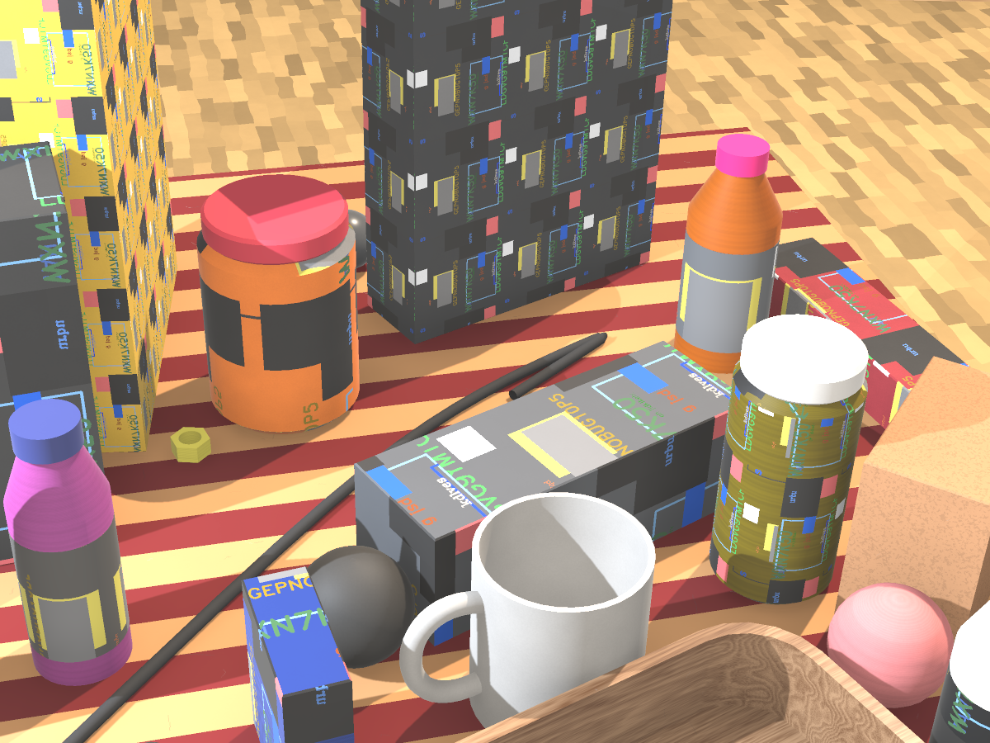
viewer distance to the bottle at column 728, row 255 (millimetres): 914
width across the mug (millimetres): 83
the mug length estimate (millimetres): 121
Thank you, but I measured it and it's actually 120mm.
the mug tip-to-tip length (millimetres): 120
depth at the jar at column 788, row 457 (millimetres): 725
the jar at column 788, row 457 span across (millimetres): 60
